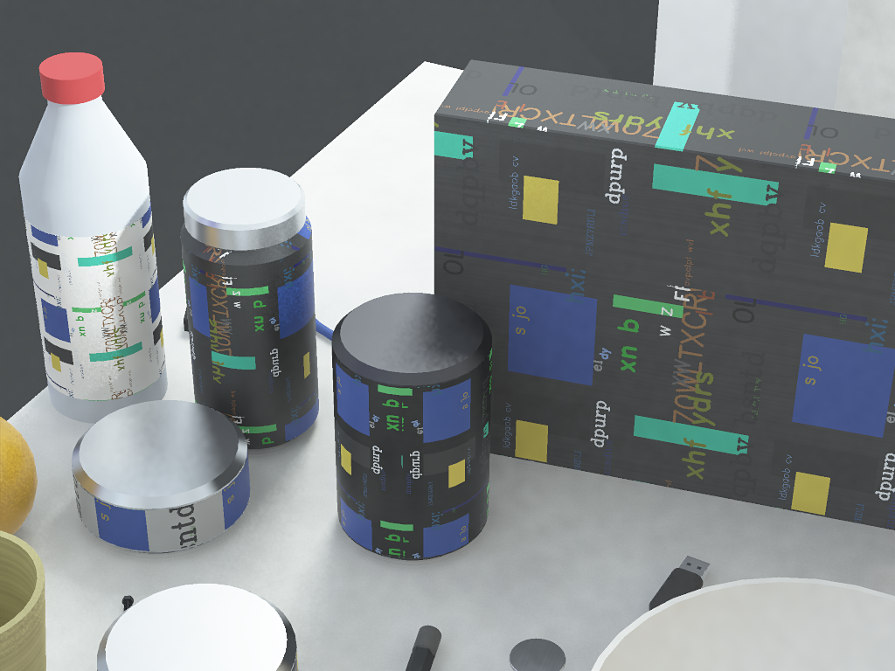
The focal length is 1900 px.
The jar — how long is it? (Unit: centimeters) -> about 14.4 centimeters
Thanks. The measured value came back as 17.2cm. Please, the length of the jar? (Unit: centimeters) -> 17.2 centimeters
